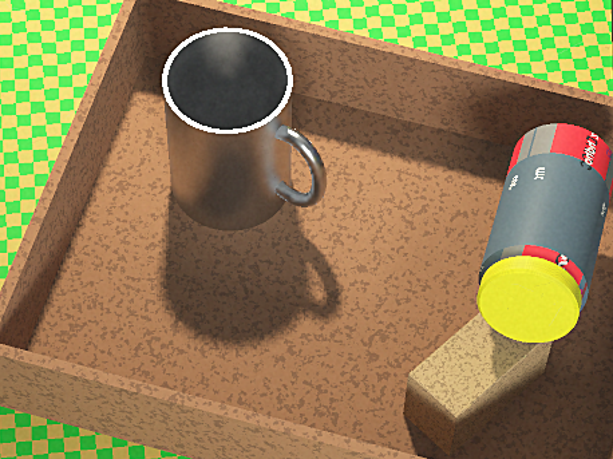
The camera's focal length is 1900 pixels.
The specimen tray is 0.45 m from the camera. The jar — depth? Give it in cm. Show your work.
Physical size ≈ 6.7 cm
Endpoints: (493, 219), (599, 246)
Size in pixels = √((599 - 493)² + (246 - 219)²) = 109 px
Distance from the camera = focal length · physical size / size in pixels = 1900 · 6.7 / 109 = 116.8 cm
